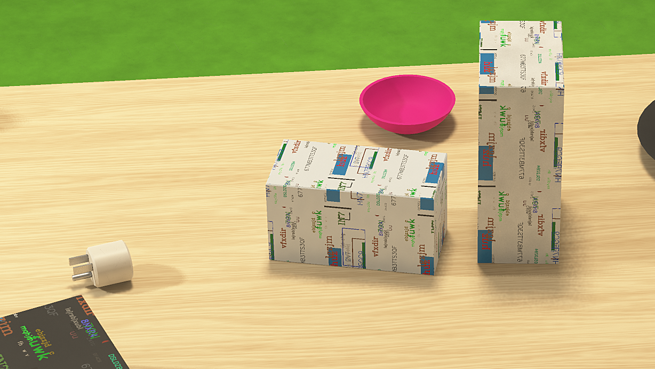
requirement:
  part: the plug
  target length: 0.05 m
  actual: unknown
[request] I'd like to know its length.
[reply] about 0.04 m
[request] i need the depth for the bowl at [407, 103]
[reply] about 2.05 m
